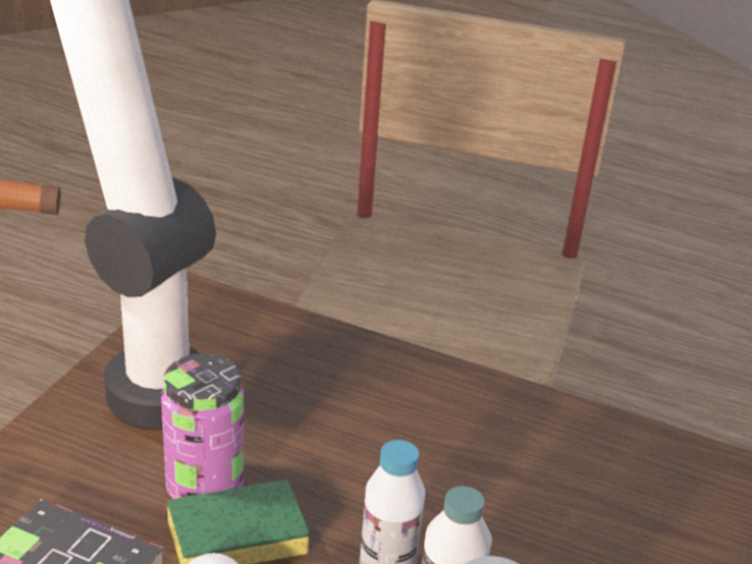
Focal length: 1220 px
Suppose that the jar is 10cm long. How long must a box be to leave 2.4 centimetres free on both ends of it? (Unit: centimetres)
That would be 14.8 centimetres.
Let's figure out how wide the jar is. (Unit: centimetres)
5.6 centimetres
